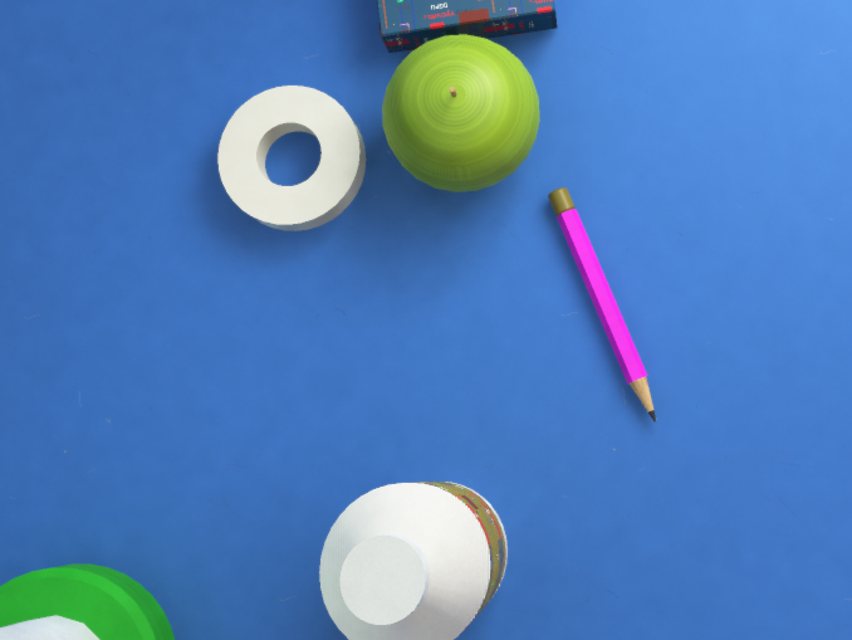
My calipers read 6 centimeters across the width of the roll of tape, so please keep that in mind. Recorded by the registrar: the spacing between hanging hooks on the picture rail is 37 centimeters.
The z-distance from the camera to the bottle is 42 centimeters.
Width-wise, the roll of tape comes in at 6 centimeters.
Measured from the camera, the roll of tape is 58 centimeters away.
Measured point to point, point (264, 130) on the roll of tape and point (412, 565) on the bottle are 22 centimeters apart.
